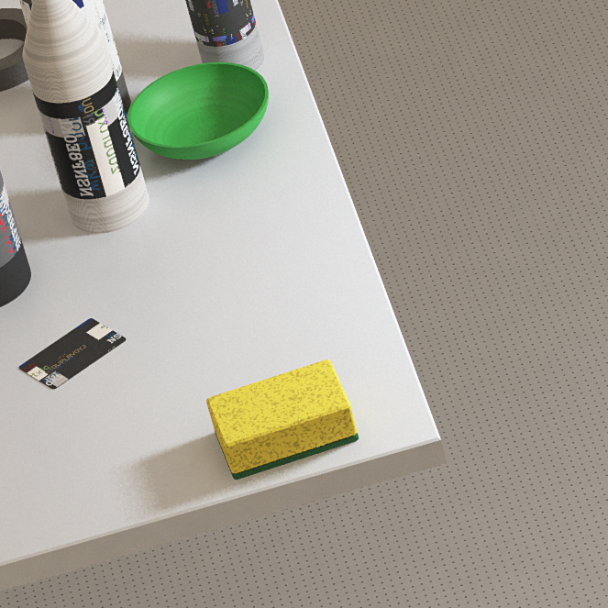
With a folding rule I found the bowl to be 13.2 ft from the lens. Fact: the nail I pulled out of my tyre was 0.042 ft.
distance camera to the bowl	13.2 ft
